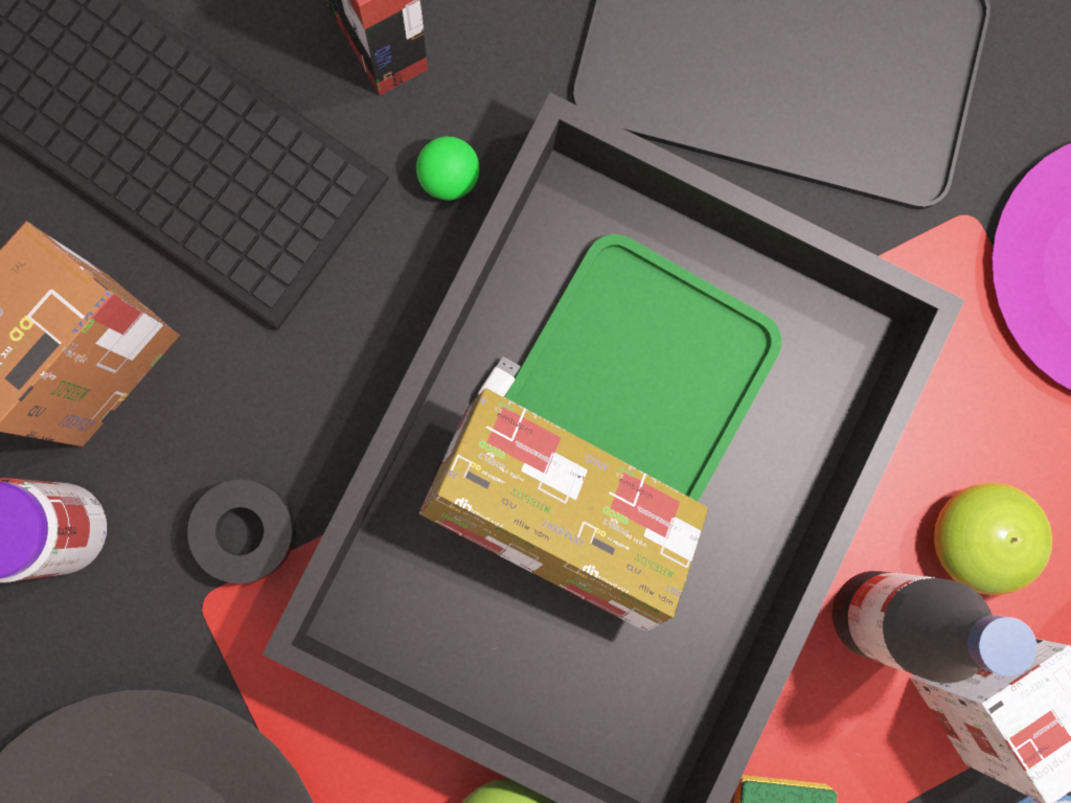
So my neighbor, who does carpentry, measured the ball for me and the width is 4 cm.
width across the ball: 4 cm
